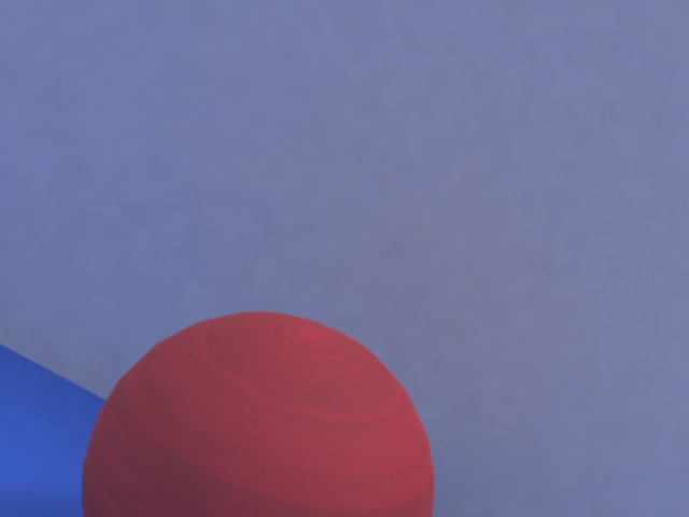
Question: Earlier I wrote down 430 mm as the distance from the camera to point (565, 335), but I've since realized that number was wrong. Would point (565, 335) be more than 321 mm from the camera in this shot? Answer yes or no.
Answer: Yes.

